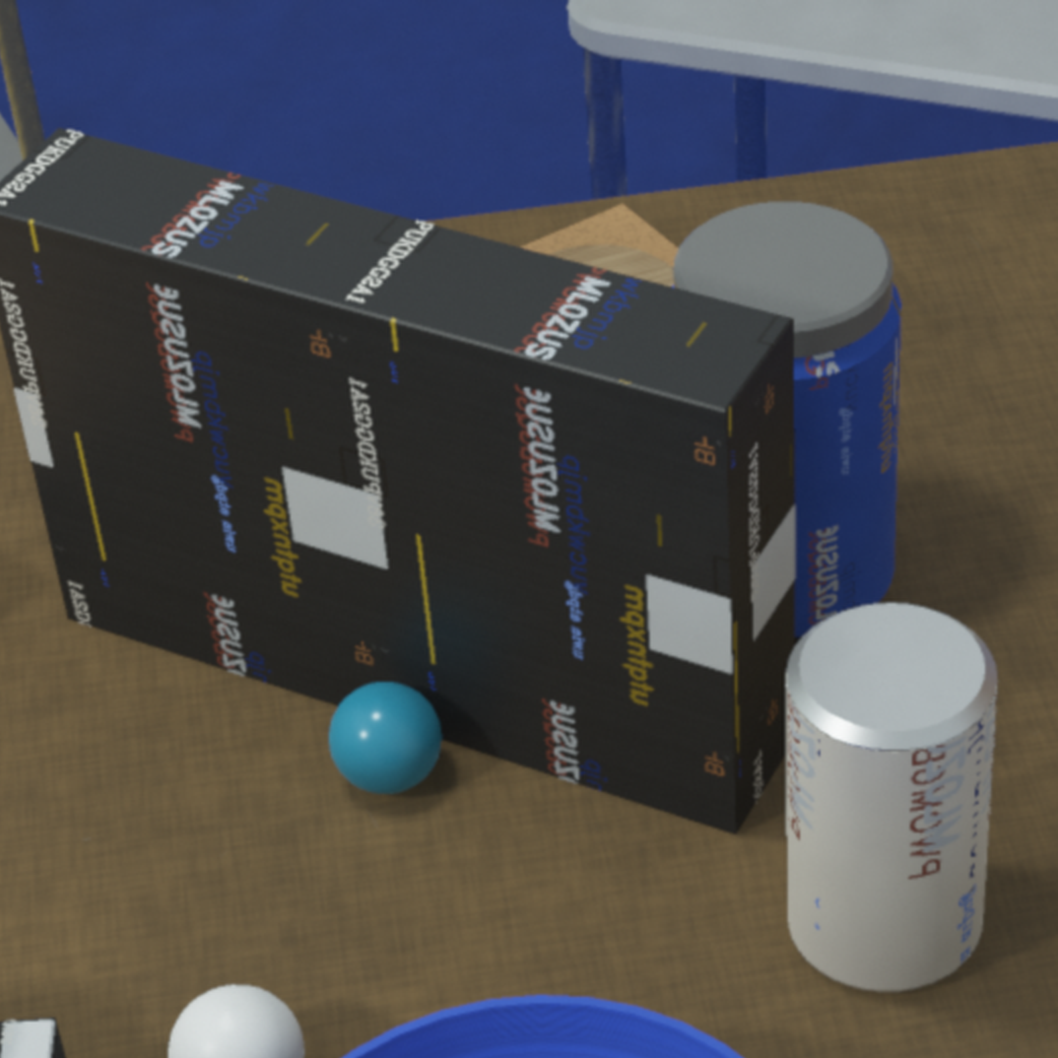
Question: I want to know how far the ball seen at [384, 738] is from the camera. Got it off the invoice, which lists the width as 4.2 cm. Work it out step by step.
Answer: Physical span = 4.2 cm (given)
Edges: (329, 738), (439, 738)
Span in the image = 439 - 329 = 110 px
Focal length ~ 2950 px
Distance from the camera = focal length * physical span / span in the image = 2950 * 4.2 / 110 = 112.6 cm
